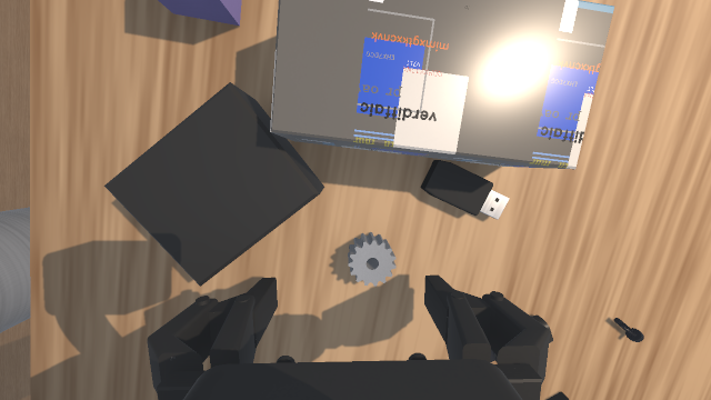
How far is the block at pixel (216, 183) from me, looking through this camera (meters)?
0.096
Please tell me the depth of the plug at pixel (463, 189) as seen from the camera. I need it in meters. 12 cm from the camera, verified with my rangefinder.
0.12
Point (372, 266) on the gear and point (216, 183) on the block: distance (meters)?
0.075
